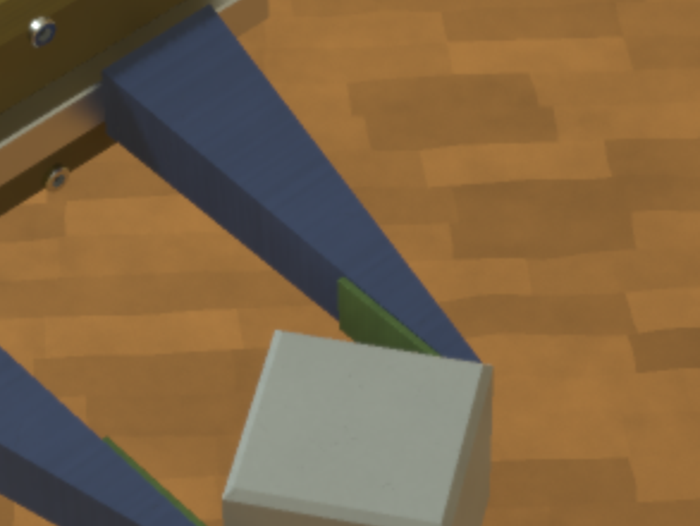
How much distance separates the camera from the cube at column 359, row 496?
roughly 526 mm
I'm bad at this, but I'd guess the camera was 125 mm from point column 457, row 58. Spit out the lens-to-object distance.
roughly 1772 mm
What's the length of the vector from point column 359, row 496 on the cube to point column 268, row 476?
roughly 13 mm
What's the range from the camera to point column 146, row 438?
roughly 1572 mm
